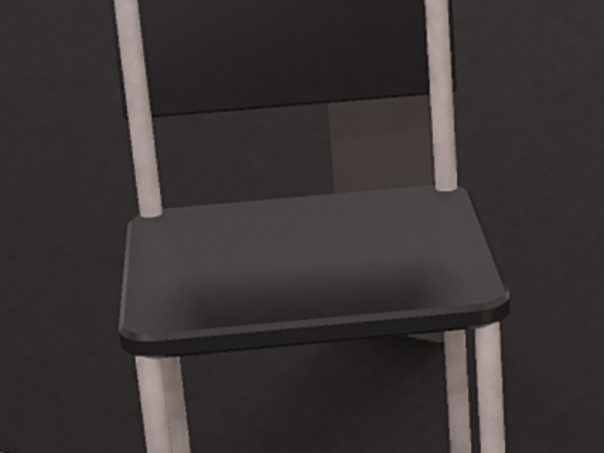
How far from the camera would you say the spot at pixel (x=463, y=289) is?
2.25 m
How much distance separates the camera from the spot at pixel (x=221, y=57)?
2.51 m
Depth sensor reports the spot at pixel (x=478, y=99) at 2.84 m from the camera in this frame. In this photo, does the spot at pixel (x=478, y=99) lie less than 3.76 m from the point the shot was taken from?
yes
